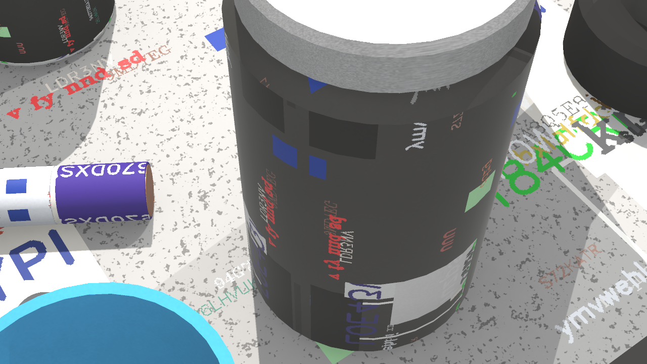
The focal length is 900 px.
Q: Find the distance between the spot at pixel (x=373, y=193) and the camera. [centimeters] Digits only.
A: 22.2
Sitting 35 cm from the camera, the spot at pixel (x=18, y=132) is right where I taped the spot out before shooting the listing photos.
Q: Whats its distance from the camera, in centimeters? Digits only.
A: 35
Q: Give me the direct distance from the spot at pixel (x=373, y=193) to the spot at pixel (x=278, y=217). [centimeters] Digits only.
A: 3.6
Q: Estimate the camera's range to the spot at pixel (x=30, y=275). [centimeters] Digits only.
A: 31.2
